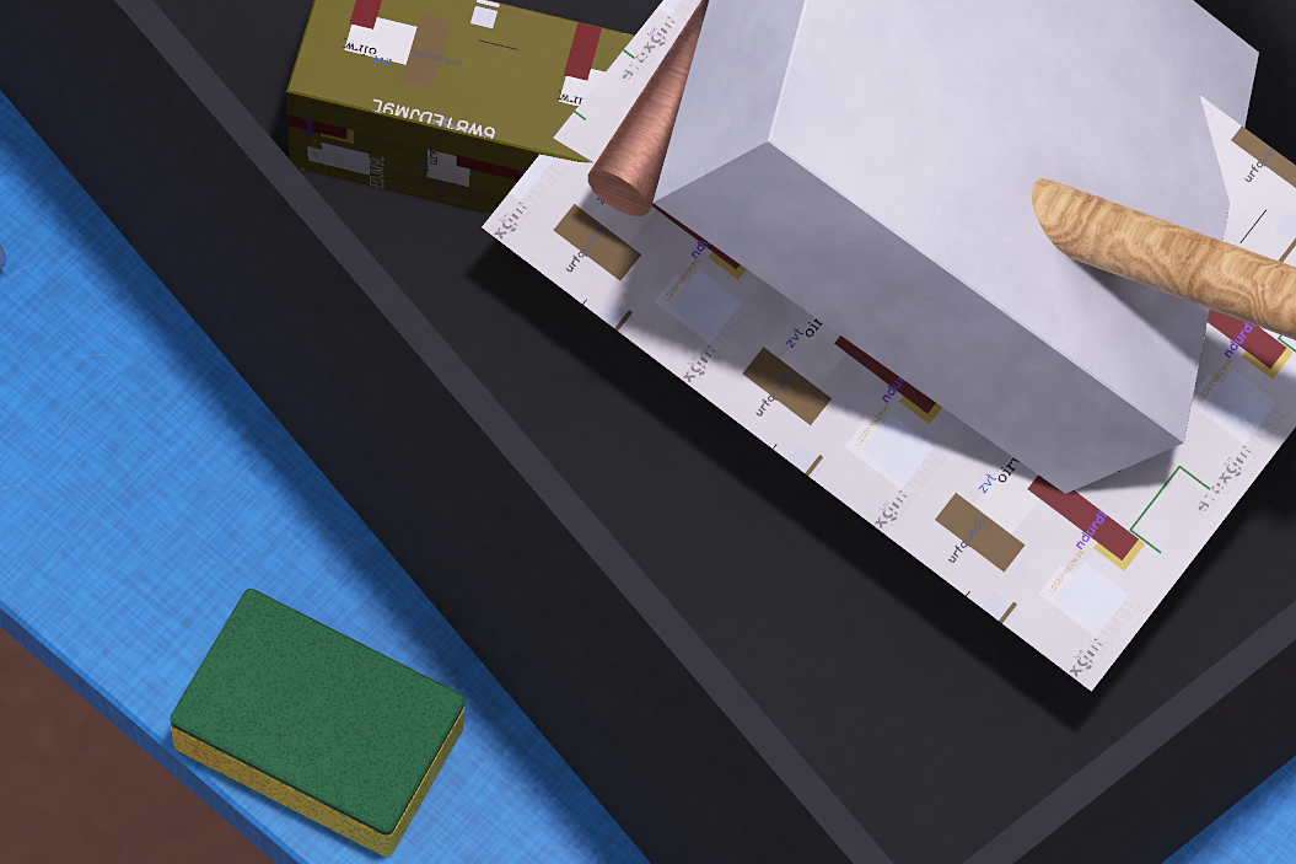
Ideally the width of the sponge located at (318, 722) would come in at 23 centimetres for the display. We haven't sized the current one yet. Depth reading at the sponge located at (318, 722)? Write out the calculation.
True span ~ 6.7 cm
Opposite edges: (277, 800), (358, 641)
Span in the image = sqrt((358 - 277)**2 + (800 - 641)**2) = 178 px
Focal length ~ 4690 px
Depth = focal length * true span / span in the image = 4690 * 6.7 / 178 = 176.5 cm
